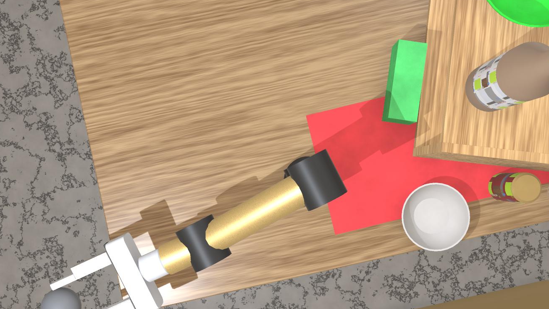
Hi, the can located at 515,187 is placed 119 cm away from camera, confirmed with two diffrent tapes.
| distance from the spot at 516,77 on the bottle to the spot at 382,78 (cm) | 44.4 |
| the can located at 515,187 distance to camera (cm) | 119 |
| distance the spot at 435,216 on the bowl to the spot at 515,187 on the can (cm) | 17.7 |
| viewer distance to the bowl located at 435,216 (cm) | 131.7 |
